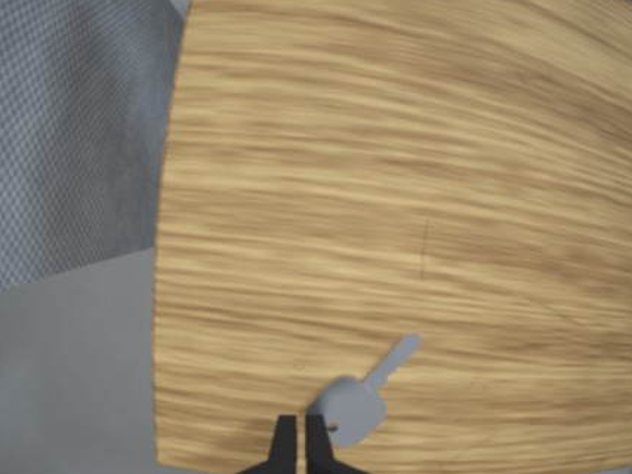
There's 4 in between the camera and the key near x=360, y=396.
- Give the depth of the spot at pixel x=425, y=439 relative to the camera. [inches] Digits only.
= 4.2
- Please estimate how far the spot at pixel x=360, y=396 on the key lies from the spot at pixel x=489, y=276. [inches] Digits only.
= 1.9
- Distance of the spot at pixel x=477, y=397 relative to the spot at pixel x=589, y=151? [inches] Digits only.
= 3.3
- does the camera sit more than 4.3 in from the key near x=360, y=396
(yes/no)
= no
